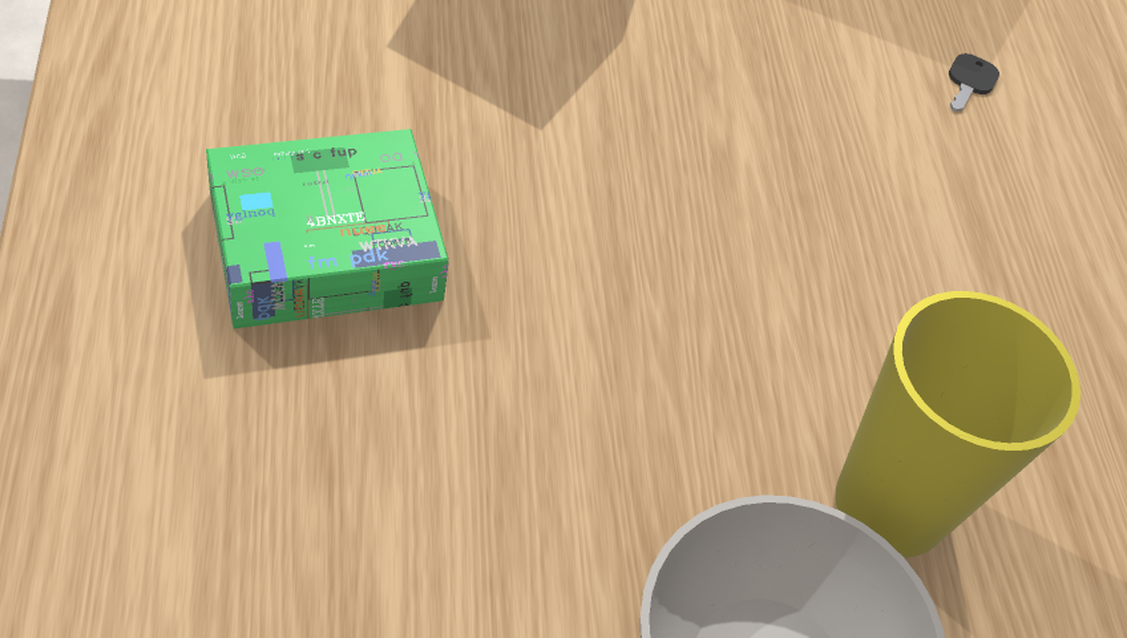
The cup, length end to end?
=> 101 mm
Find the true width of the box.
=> 88 mm
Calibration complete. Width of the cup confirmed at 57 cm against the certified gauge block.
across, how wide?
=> Roughly 57 mm. The 57 cm figure must have the wrong number or unit.
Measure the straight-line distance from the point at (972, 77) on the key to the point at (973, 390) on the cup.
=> 249 mm
